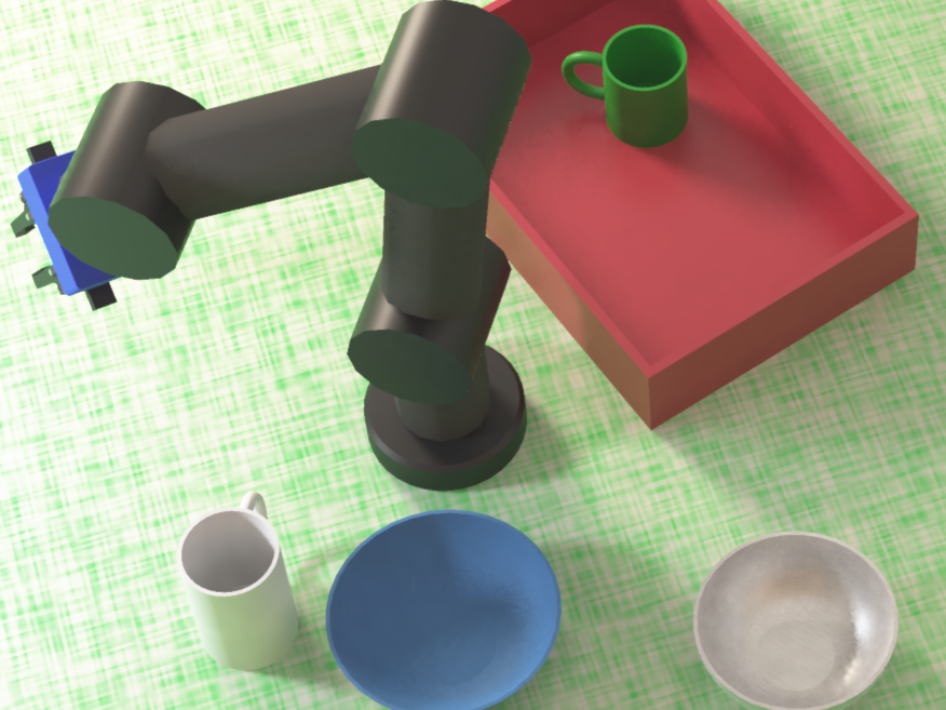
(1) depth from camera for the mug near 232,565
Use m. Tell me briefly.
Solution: Around 2.33 m.
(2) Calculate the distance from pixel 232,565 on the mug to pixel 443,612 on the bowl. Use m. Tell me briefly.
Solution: Looks like 0.16 m.
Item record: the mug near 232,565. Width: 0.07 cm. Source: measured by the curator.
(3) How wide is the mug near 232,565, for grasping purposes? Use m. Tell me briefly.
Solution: Roughly 0.07 m. The 0.07 cm figure must have the wrong number or unit.
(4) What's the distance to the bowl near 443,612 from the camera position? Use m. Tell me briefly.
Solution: It's about 2.34 m away.
